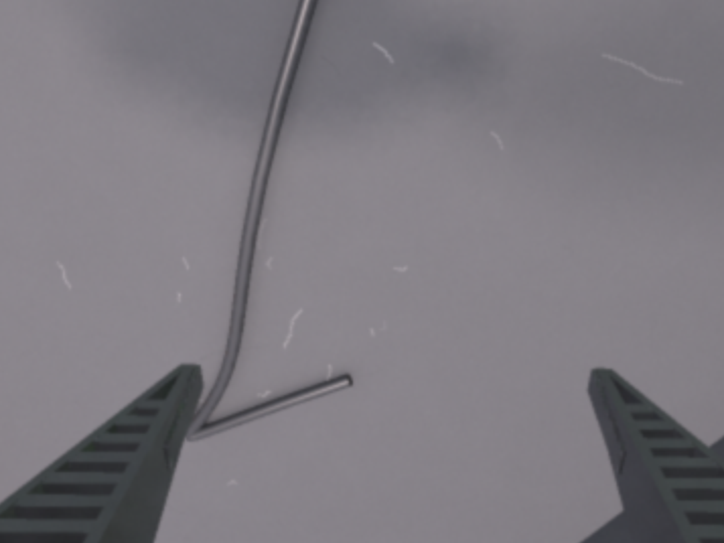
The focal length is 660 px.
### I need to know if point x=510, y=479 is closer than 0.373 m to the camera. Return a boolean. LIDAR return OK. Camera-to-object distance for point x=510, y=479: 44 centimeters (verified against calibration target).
False

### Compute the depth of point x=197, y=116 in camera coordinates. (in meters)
0.31

